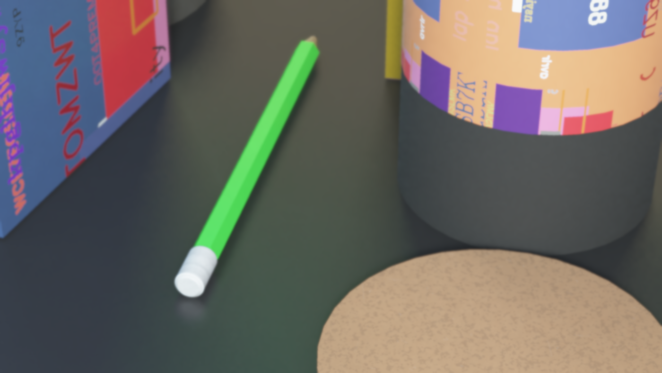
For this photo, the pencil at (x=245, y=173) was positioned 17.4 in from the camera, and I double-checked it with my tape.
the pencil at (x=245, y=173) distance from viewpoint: 17.4 in
